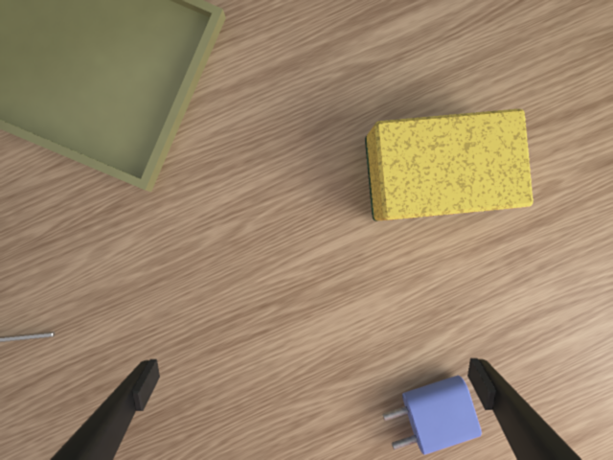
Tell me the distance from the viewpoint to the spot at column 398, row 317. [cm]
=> 26.9 cm
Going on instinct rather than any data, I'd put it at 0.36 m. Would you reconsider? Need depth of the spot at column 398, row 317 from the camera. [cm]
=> 26.9 cm
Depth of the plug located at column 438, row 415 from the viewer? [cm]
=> 25.3 cm
